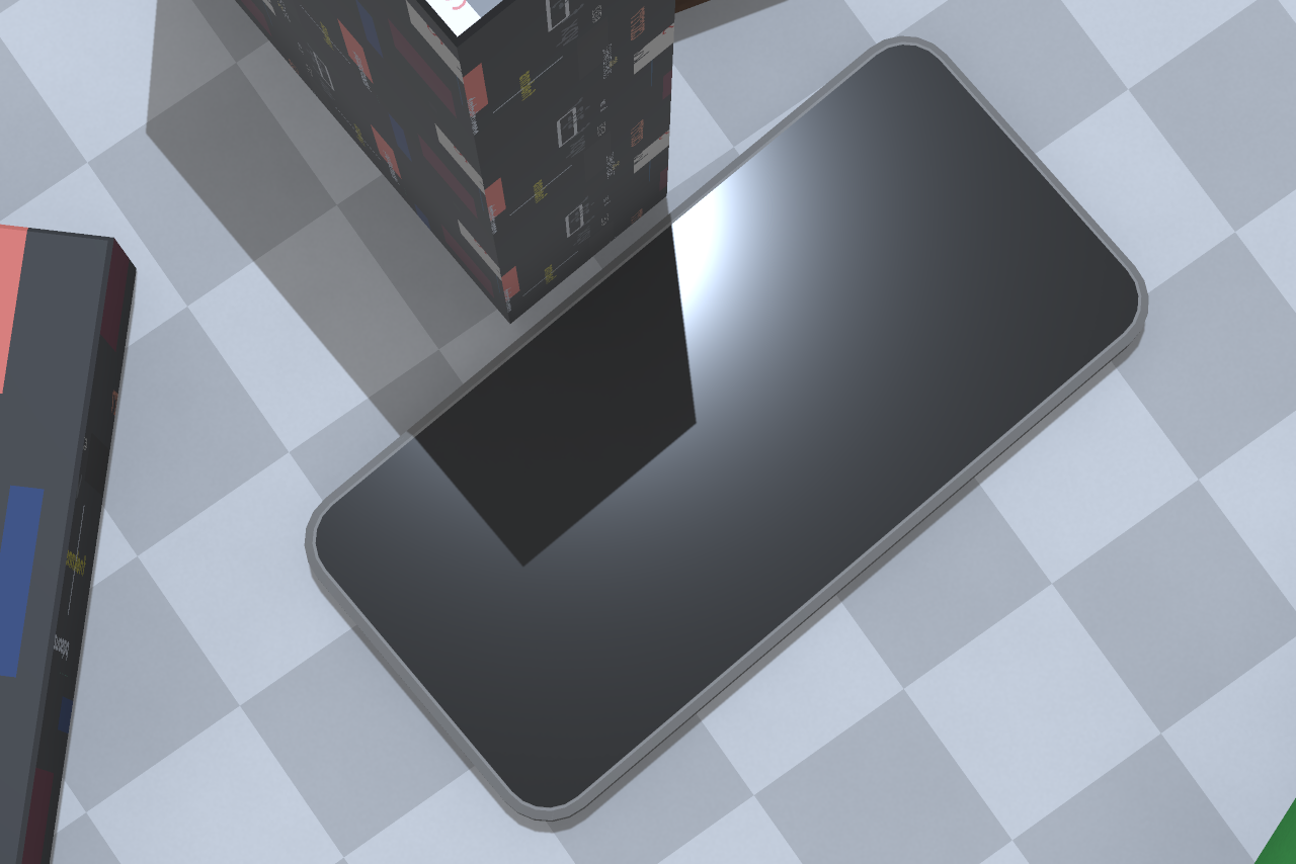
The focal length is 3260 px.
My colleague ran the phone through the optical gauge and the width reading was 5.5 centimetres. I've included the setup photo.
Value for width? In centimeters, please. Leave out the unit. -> 5.5
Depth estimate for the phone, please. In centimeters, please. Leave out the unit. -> 44.7
